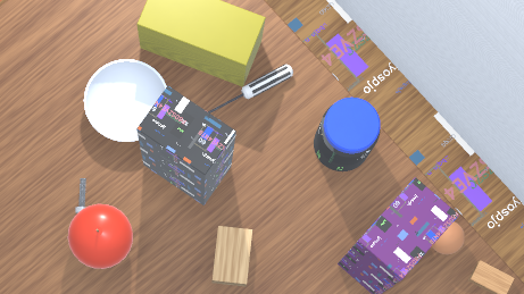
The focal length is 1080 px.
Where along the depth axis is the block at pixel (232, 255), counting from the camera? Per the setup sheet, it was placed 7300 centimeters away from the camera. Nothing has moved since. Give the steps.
7300 centimeters can't be right, so I'll go by the picture.
True size ≈ 7.1 cm
Endpoints: (229, 284), (235, 228)
Size in pixels = √((235 - 229)² + (284 - 228)²) = 56 px
Distance from the camera = focal length · true size / size in pixels = 1080 · 7.1 / 56 = 136.9 cm
